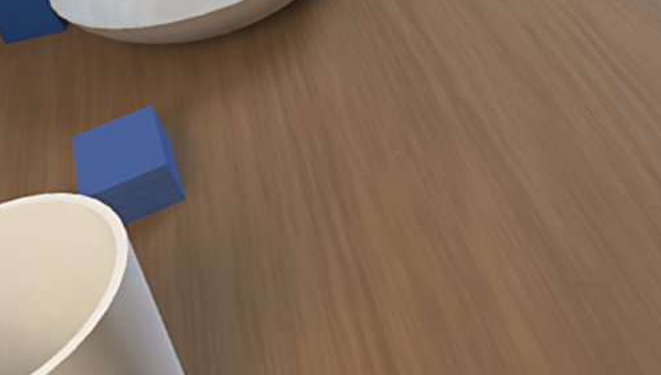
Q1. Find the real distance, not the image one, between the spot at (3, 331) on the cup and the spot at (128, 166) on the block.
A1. Looks like 12.4 cm.

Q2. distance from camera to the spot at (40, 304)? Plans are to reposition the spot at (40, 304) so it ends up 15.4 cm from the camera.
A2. Roughly 29.3 cm.

